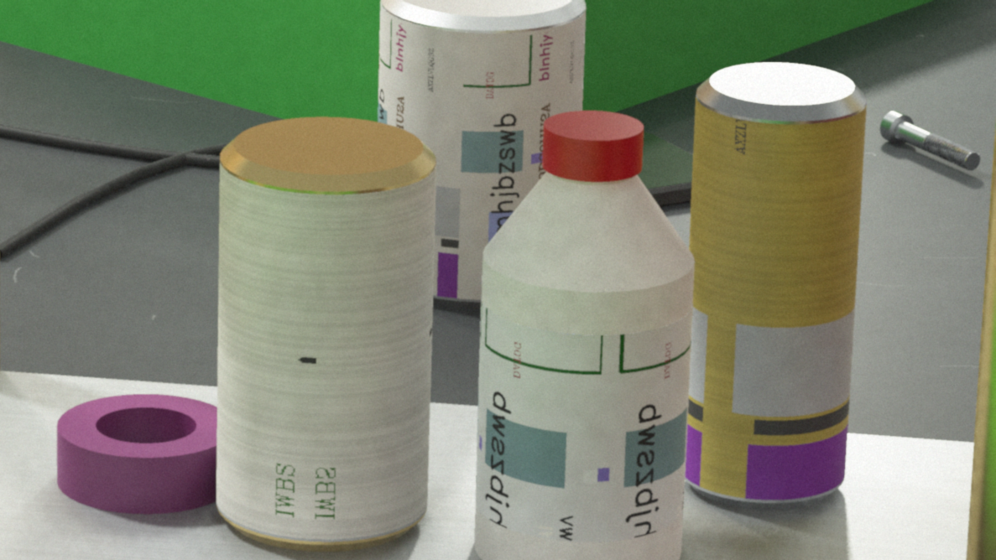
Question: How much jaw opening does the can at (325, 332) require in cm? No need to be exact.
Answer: 7

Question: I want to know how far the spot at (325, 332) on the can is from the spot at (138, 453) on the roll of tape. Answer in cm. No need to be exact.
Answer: 9

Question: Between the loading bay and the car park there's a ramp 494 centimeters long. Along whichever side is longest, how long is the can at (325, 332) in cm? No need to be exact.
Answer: 13

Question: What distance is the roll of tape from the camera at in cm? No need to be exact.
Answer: 150

